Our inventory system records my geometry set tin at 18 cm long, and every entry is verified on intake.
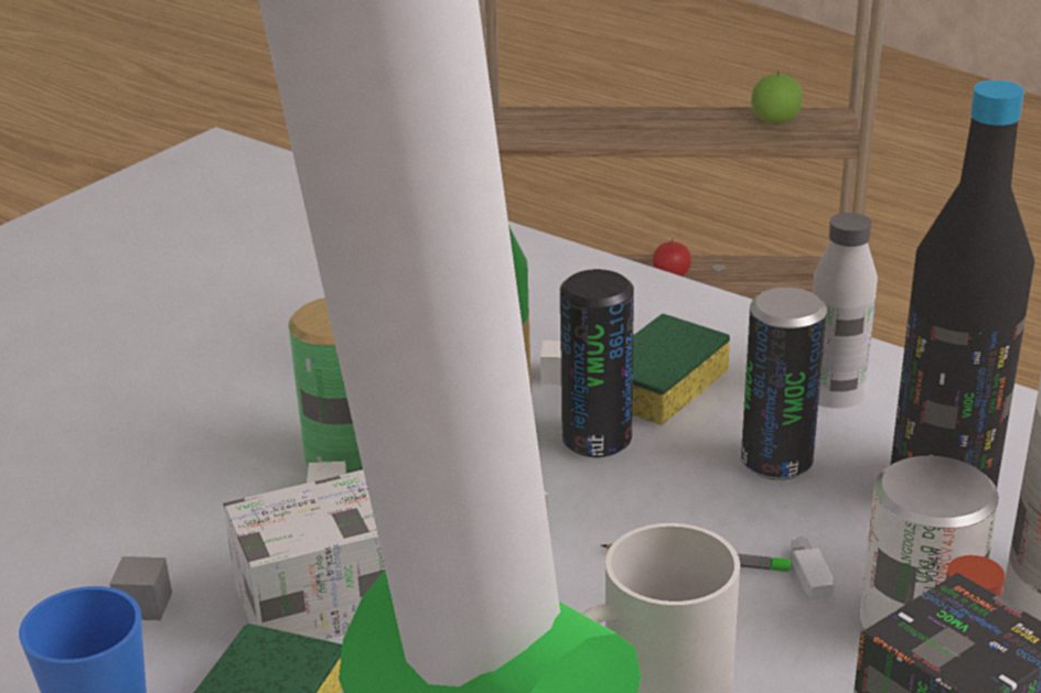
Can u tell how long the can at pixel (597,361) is 13.9 cm
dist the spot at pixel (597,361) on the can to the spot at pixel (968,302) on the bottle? 26.4 cm
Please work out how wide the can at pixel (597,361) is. 5.2 cm
